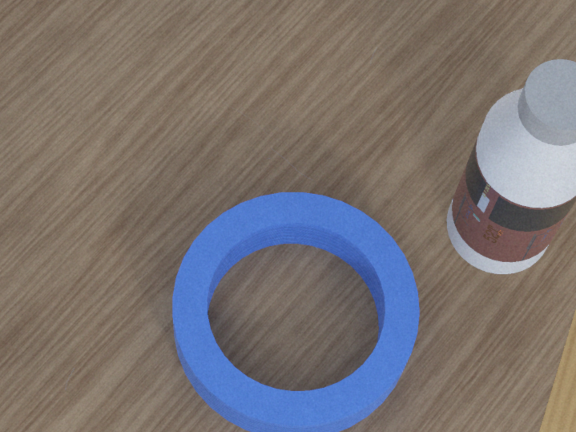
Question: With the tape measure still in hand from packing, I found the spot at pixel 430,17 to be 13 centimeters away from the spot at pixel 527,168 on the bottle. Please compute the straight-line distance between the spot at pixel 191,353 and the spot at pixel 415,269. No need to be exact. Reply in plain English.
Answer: Straight line: 9 centimeters.

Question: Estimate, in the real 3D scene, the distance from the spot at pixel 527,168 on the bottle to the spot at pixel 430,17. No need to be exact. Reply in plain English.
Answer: I get 13 centimeters.

